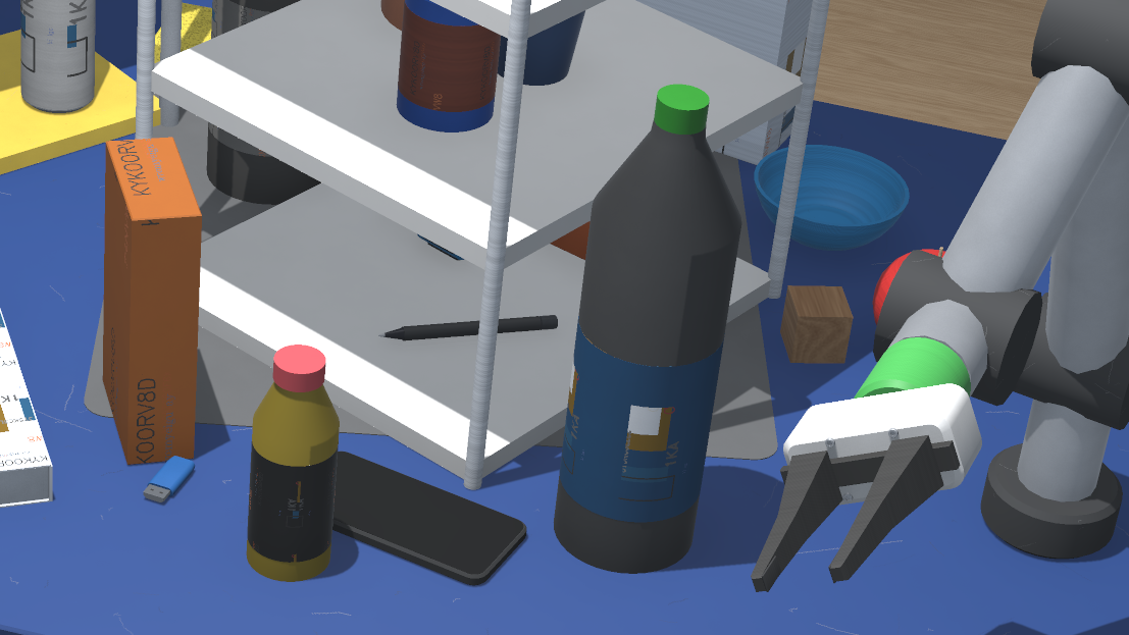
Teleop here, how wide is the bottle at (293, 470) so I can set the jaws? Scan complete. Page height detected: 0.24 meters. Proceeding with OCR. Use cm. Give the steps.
Distance ≈ 172.2 cm
Edges: (251, 460), (336, 465)
Size in the image = √((336 − 251)² + (465 − 460)²) = 85 px
Focal length ≈ 2940 px
Actual size = distance × size in the image / focal length = 172.2 × 85 / 2940 = 5.0 cm
